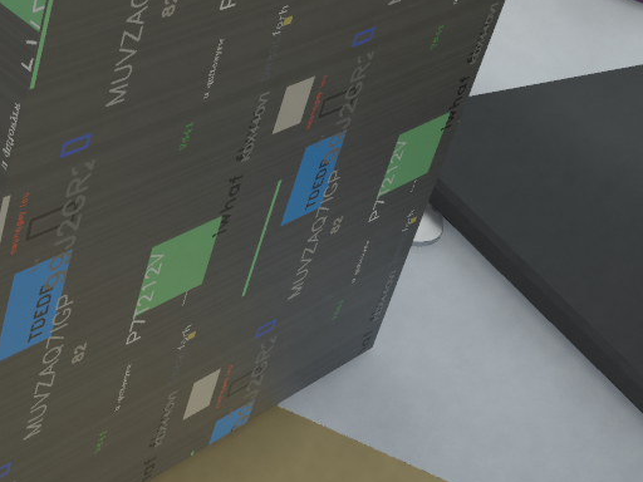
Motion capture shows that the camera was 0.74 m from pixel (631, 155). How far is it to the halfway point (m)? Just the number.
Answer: 0.37
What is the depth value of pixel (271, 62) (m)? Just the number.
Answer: 0.443
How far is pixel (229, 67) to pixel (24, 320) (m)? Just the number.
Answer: 0.078
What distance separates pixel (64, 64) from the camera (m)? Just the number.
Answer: 0.376
